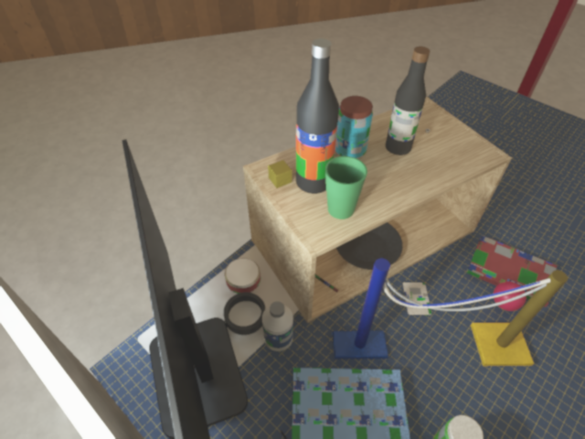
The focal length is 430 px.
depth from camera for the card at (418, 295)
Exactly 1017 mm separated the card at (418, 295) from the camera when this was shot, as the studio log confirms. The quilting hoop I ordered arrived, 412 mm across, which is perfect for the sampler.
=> 1017 mm
